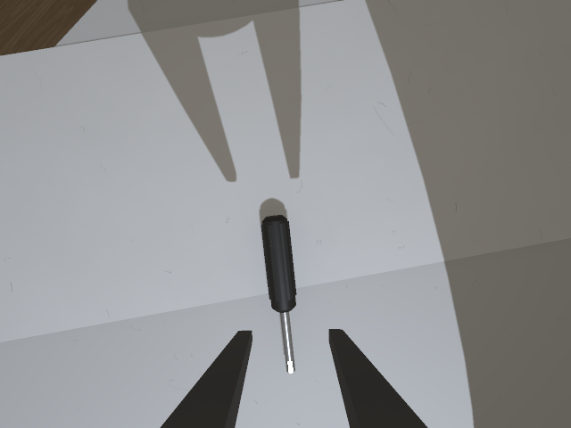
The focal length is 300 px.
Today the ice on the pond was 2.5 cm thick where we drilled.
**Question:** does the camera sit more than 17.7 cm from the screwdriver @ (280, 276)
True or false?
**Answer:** True

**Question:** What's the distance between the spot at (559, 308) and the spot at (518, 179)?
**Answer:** Around 11.5 cm

